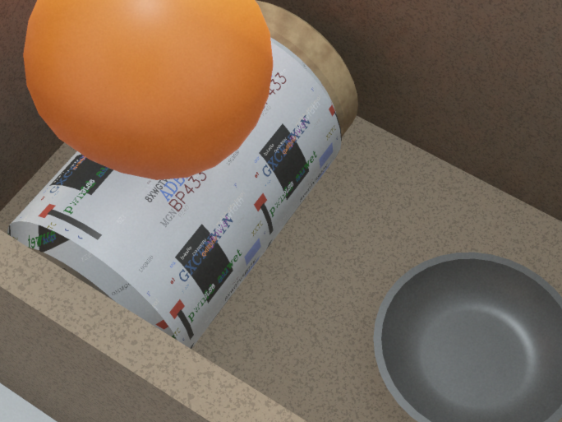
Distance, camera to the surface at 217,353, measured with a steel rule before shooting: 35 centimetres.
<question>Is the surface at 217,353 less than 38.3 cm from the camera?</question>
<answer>Yes</answer>
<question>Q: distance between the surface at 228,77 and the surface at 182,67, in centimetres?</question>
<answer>1.3 cm</answer>
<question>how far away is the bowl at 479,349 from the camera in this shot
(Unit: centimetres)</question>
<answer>34.8 cm</answer>
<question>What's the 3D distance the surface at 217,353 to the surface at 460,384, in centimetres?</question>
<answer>8.2 cm</answer>
